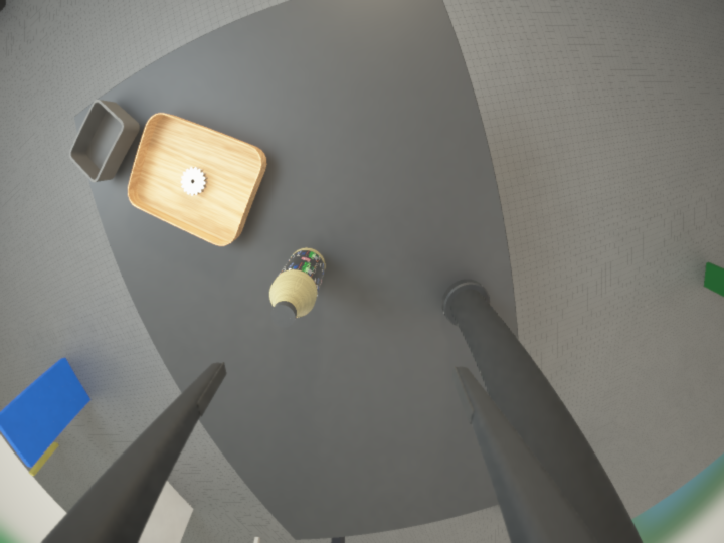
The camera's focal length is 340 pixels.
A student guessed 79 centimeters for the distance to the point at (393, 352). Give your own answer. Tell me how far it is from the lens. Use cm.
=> 64.4
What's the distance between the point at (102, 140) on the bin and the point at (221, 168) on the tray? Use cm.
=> 29.1
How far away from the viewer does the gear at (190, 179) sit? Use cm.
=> 52
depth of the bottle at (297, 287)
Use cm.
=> 43
